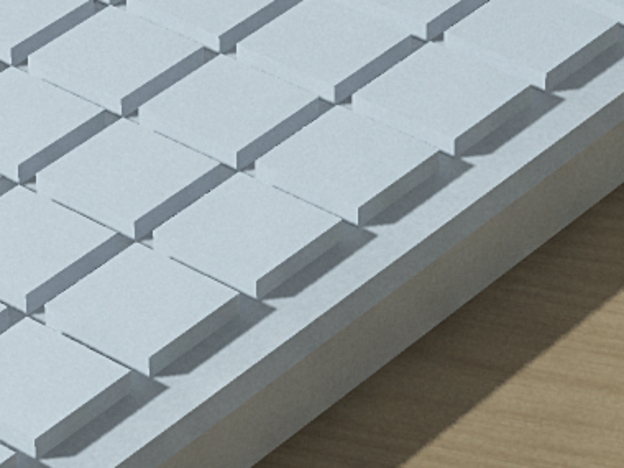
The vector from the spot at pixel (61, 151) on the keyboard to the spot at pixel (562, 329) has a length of 7 cm.
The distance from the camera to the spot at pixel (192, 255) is 42 cm.
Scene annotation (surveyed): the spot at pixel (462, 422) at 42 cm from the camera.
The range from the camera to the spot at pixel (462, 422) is 42 cm.
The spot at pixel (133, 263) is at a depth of 42 cm.
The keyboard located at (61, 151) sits 44 cm from the camera.
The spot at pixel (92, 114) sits 44 cm from the camera.
